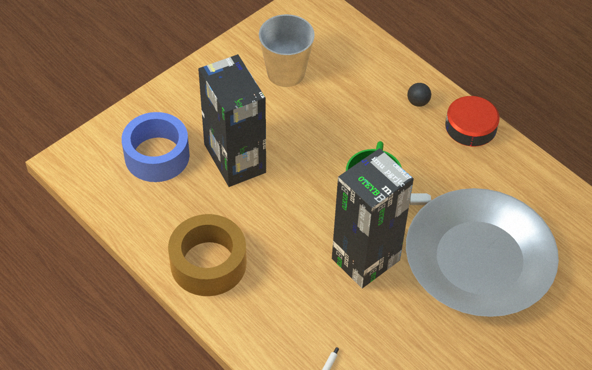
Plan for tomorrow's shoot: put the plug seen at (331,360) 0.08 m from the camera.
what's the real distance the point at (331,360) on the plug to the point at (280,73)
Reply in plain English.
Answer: Between the point at (331,360) on the plug and the point at (280,73), the distance is 0.52 m.
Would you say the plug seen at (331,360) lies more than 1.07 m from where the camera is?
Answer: Yes.
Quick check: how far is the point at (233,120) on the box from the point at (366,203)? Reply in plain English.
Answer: A straight line from the point at (233,120) on the box to the point at (366,203) would be 0.26 m long.
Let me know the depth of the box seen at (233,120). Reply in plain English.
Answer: The z-distance from the camera to the box seen at (233,120) is 1.69 m.
